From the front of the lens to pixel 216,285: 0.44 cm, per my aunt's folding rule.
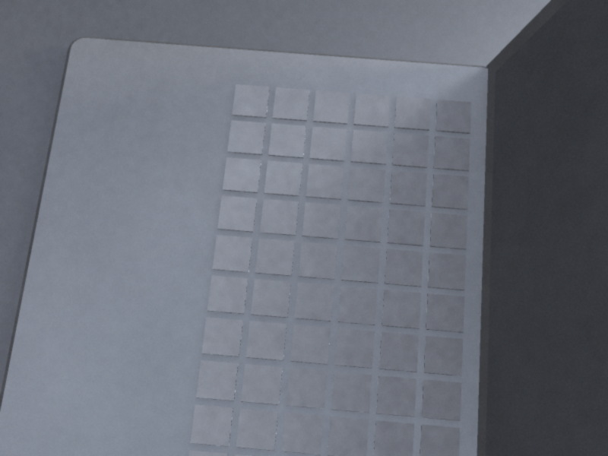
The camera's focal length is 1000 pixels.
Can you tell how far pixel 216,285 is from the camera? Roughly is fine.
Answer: I think there's been a mix-up: it looks like 0.44 m, not 0.44 cm.
